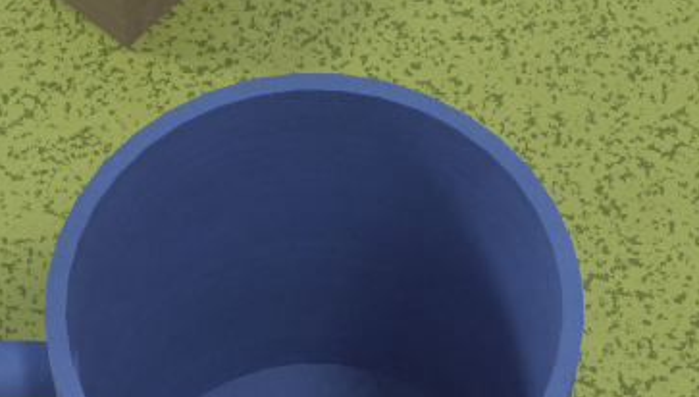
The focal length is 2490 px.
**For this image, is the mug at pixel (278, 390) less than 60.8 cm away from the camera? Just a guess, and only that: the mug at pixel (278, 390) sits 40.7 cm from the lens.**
Yes

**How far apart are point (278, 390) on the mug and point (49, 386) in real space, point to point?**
9.1 cm

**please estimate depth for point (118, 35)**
48.4 cm

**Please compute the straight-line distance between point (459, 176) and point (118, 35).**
12.7 cm

